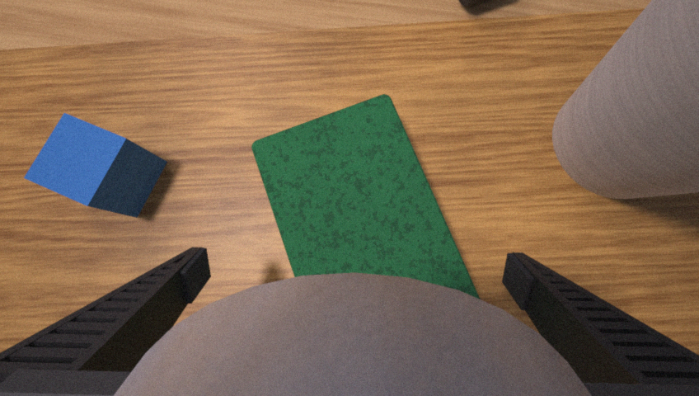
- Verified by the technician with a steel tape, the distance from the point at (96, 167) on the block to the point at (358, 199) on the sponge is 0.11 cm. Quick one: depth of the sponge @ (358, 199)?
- 0.146 m.
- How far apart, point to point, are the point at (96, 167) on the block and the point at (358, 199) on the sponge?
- That 0.11 cm doesn't fit this picture. I'd estimate 0.112 m.
